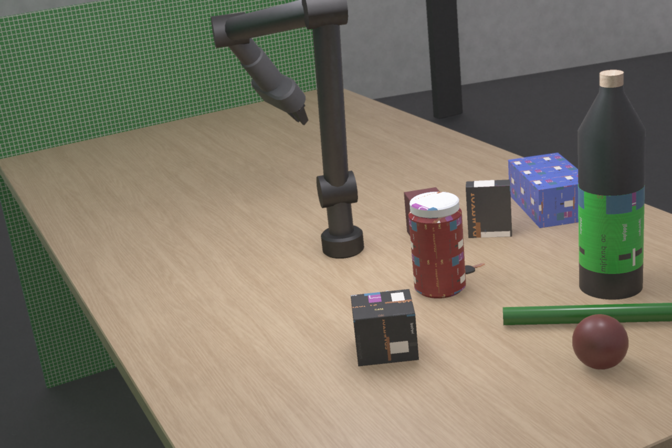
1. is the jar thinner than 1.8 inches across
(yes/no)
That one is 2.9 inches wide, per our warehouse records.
no
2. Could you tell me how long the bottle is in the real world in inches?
12.4
